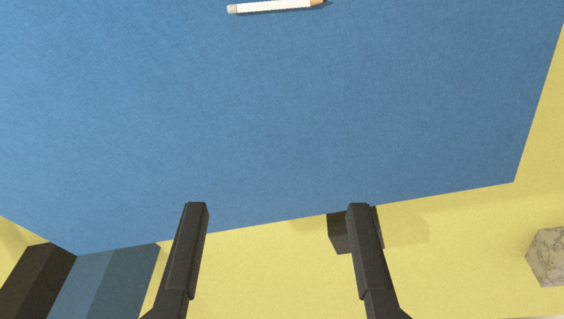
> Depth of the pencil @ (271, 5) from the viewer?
0.32 meters
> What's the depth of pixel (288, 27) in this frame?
0.345 meters
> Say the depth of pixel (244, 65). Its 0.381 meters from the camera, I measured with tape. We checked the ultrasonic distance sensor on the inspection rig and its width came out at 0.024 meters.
0.381 meters
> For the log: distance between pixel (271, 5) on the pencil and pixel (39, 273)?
2.702 meters
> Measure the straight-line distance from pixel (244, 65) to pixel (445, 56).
0.244 meters
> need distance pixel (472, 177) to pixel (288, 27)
0.416 meters
